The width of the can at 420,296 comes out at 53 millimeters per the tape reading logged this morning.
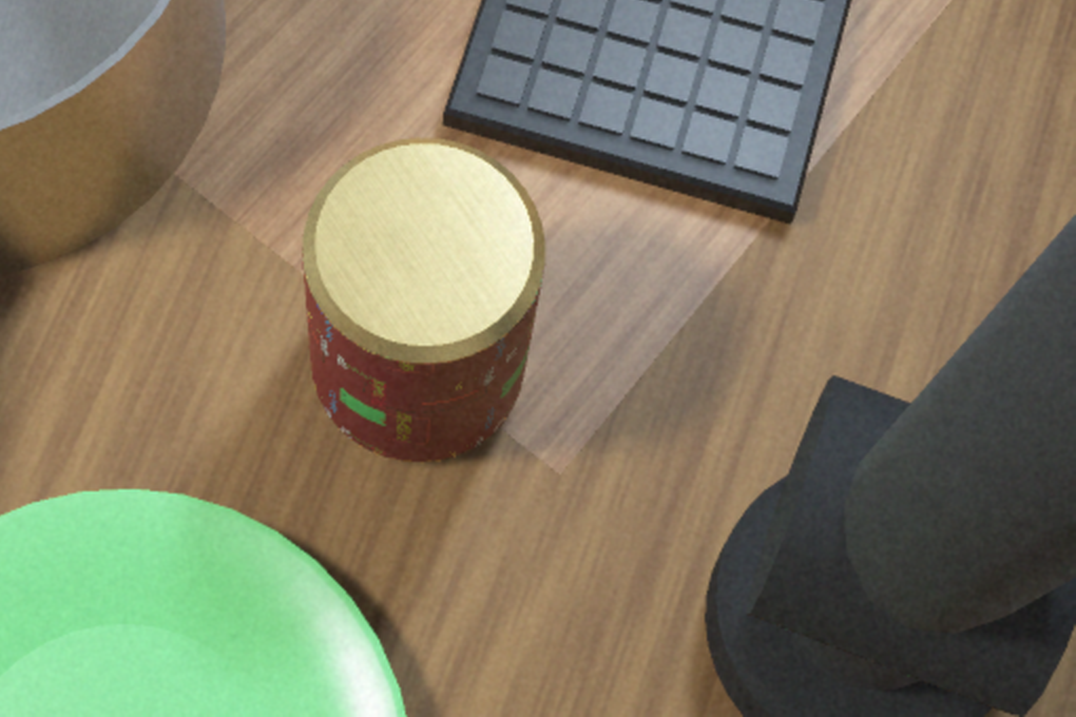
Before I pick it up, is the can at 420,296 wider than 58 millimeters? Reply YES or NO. NO
